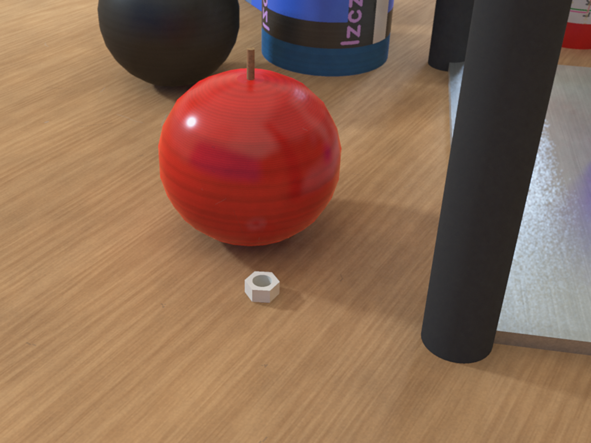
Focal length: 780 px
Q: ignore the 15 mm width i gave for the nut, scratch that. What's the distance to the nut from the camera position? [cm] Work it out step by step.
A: Real size: about 1.1 cm
Opposite edges: (245, 286), (279, 287)
Size in pixels = sqrt((279 - 245)^2 + (287 - 286)^2) = 34 px
Depth = focal length * real size / size in pixels = 780 * 1.1 / 34 = 25.2 cm
